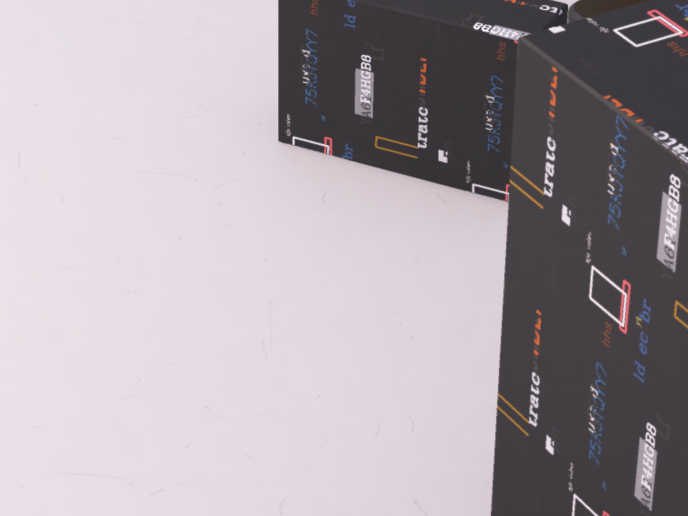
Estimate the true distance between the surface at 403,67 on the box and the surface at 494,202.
Roughly 0.05 m.
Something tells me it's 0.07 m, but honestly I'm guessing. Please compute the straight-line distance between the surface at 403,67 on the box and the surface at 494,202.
Roughly 0.05 m.
